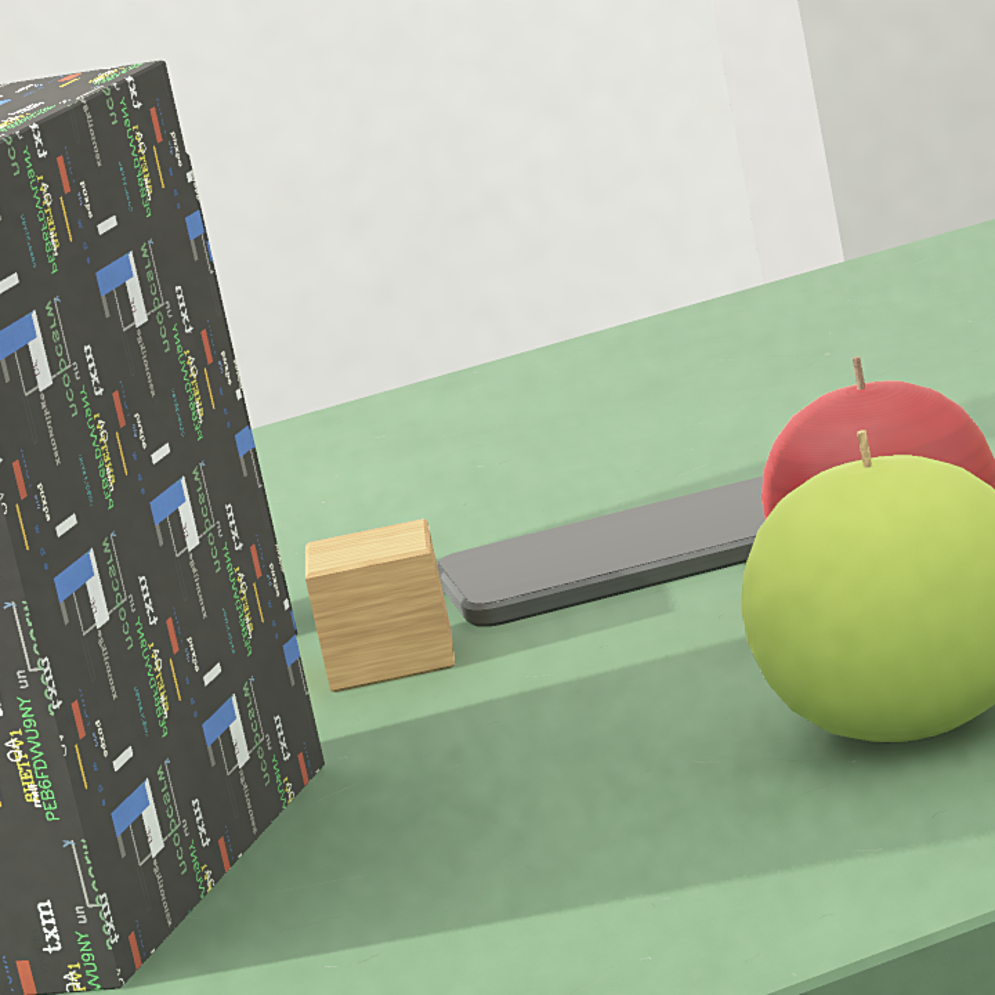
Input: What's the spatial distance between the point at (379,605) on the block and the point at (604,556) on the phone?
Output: Estimated: 10.1 centimetres.
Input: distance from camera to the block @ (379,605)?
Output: Depth: 115.6 centimetres.
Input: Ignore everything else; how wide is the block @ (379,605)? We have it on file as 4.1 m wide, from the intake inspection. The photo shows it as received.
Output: I think there's been a mix-up: it looks like 4.1 centimetres, not 4.1 m.
